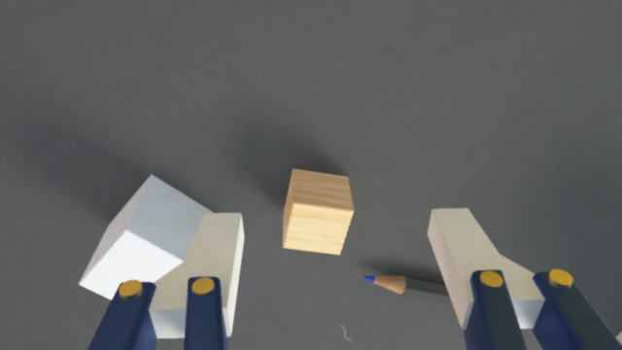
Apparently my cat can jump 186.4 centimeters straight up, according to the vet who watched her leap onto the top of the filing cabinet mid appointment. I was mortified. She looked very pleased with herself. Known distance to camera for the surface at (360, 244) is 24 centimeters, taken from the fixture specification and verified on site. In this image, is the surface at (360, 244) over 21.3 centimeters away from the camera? Yep.
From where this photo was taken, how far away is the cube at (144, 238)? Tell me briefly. 18.2 centimeters.
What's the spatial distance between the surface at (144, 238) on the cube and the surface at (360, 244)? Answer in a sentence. I get 10.9 centimeters.
